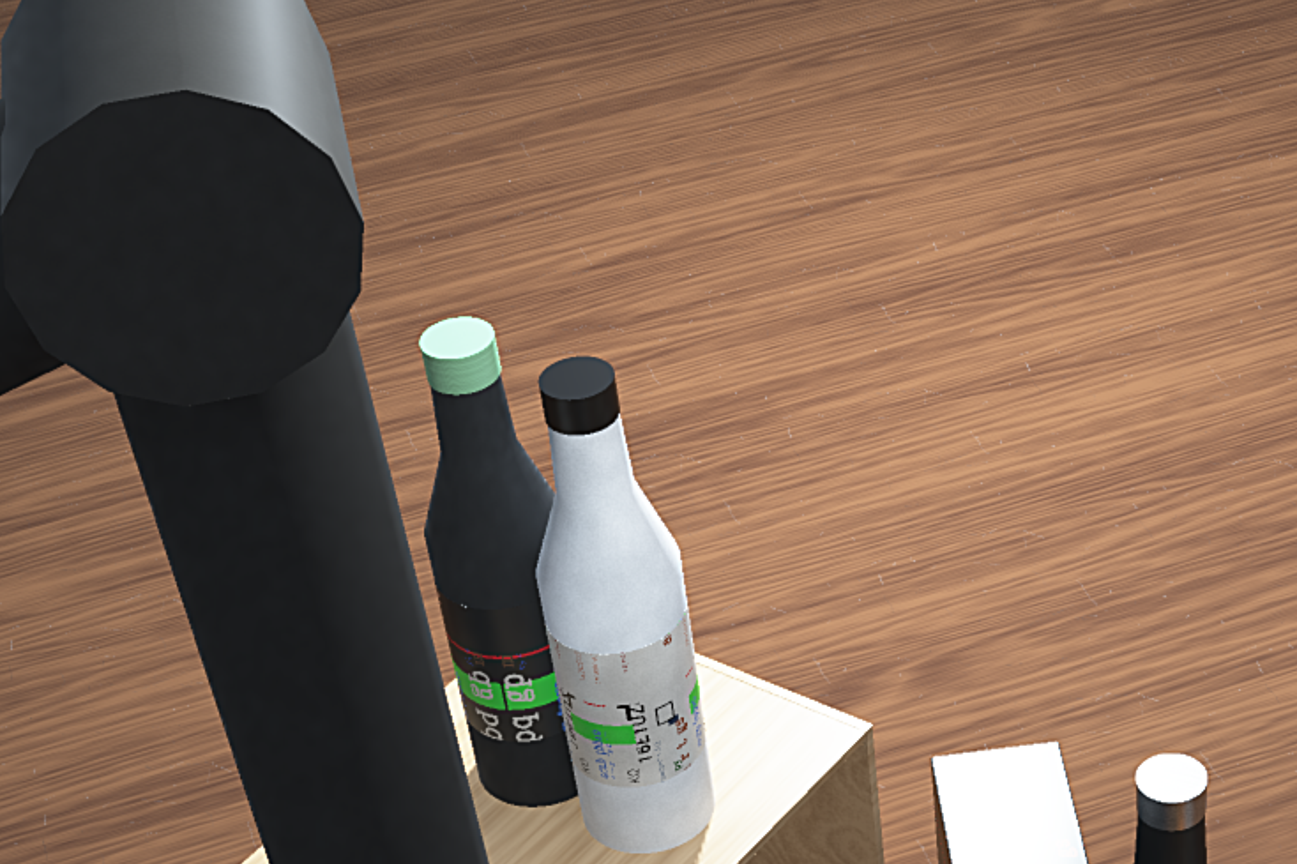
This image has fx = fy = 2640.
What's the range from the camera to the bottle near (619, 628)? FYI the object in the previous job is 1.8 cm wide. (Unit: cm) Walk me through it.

True size ≈ 5.8 cm
Opposite edges: (544, 616), (684, 592)
Size in the image = √((684 - 544)² + (616 - 592)²) = 142 px
Distance from the camera = focal length · true size / size in the image = 2640 · 5.8 / 142 = 107.8 cm
